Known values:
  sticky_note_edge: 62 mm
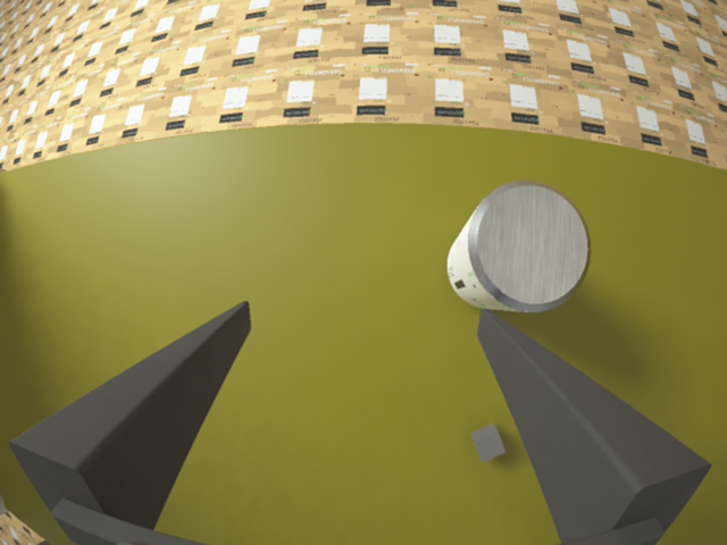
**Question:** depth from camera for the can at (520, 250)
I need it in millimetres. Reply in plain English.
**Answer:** The camera is 167 mm from the can at (520, 250).

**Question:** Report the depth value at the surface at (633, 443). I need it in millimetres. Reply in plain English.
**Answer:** Depth: 62 mm.

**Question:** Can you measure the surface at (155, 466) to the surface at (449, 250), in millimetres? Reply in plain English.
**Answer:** It comes to 256 mm.

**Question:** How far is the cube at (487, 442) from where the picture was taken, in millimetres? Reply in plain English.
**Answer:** The cube at (487, 442) sits about 256 mm away.

